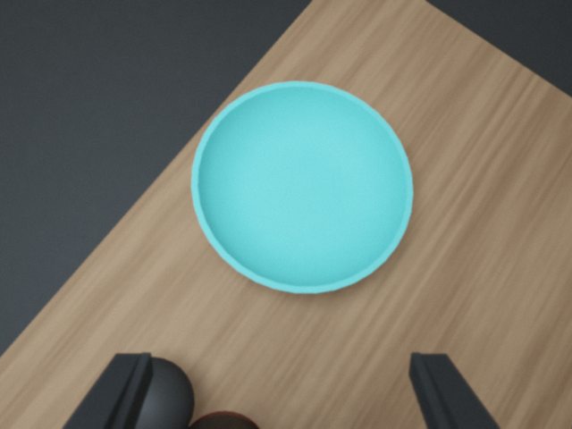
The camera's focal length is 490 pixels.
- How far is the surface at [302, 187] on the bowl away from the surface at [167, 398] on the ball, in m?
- 0.126 m
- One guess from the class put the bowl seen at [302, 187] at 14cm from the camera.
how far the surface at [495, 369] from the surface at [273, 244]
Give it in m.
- 0.132 m
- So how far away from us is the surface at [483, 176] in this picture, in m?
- 0.284 m
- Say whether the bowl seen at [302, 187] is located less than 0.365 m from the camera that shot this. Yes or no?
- yes
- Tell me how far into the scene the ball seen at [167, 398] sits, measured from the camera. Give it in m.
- 0.202 m
